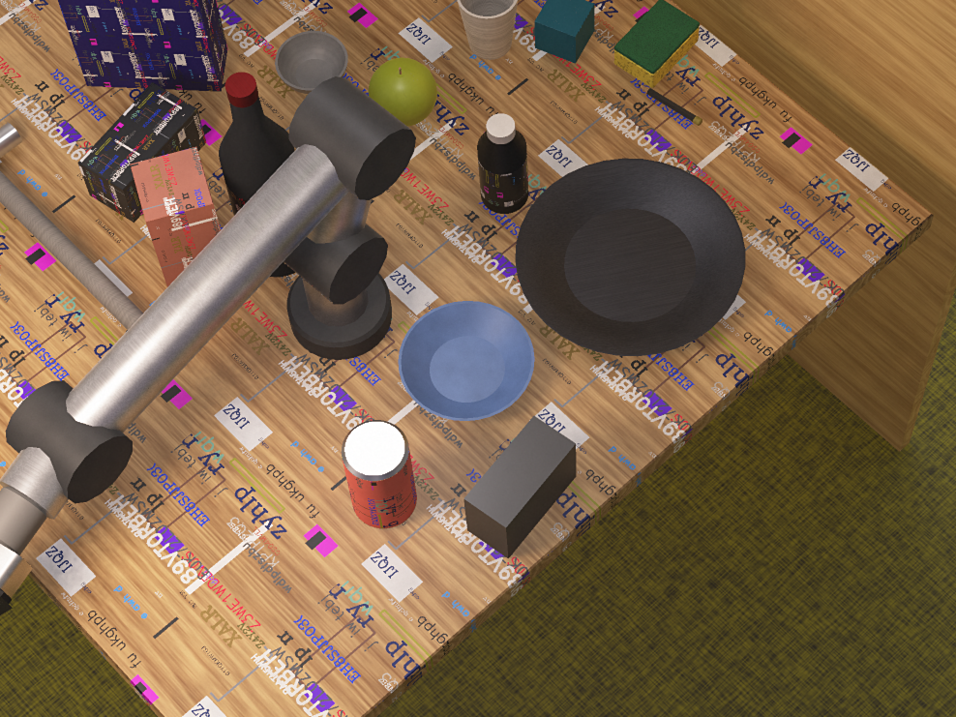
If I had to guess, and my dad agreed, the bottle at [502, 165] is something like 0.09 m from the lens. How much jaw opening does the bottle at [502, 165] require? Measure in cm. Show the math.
Depth ~ 233.4 cm
Opposite edges: (478, 164), (526, 162)
Span in the image = sqrt((526 - 478)**2 + (164 - 162)**2) = 48 px
Focal length ~ 2210 px
Actual span = depth * span in the image / focal length = 233.4 * 48 / 2210 = 5.1 cm
